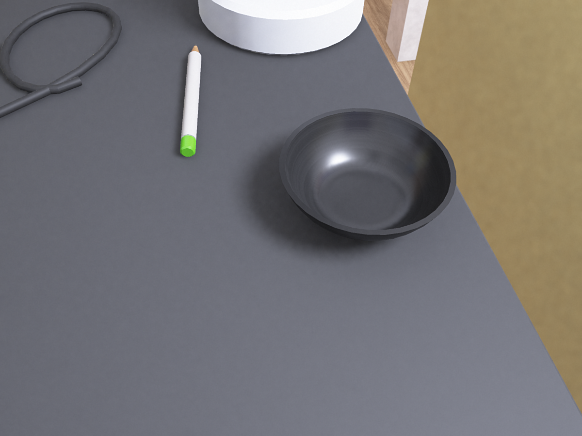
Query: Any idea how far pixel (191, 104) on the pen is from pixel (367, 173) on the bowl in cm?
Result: About 11.9cm, straight-line.
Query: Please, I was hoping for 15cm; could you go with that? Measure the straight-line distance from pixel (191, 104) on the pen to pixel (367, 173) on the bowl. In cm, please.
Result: It's about 11.9cm.
